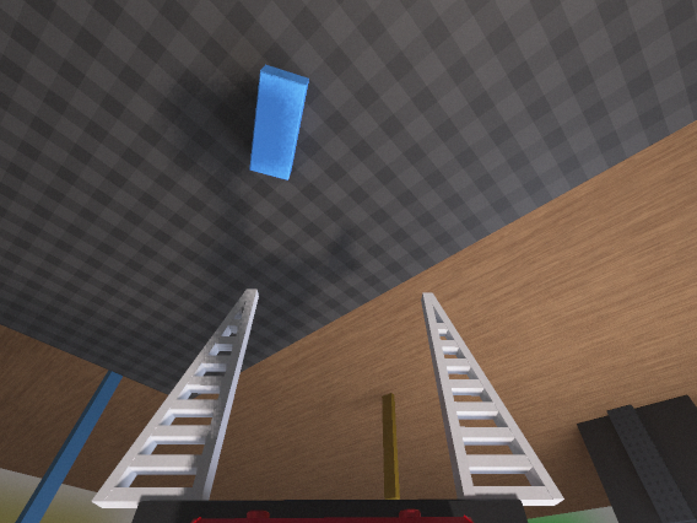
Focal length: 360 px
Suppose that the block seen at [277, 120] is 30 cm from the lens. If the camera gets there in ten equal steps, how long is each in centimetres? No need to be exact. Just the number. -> 3
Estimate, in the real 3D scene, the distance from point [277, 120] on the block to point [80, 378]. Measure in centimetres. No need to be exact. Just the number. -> 309
